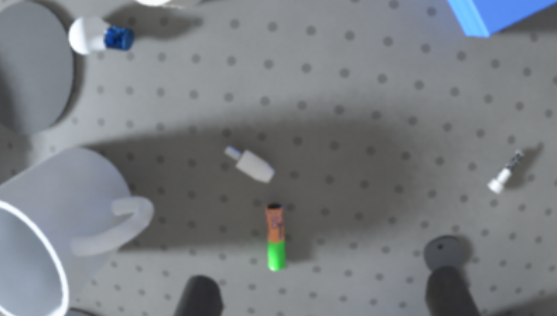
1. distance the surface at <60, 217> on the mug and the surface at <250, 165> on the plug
That's roughly 4.5 inches.
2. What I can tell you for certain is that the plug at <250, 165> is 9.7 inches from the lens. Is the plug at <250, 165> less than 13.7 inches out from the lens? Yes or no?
Yes.
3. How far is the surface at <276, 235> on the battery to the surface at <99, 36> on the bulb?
6.5 inches
